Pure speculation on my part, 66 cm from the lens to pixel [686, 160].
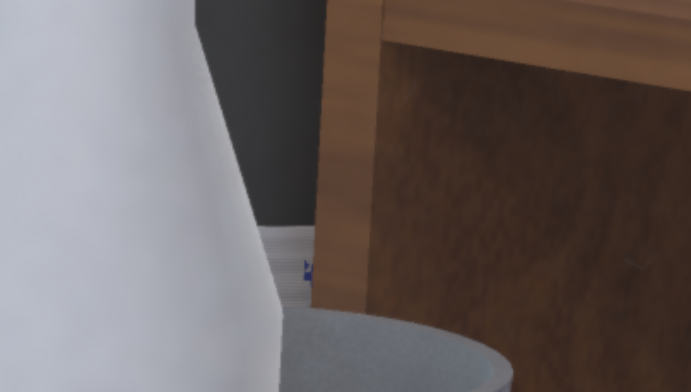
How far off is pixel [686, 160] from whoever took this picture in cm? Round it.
91 cm.

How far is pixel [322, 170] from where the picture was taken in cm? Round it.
83 cm.

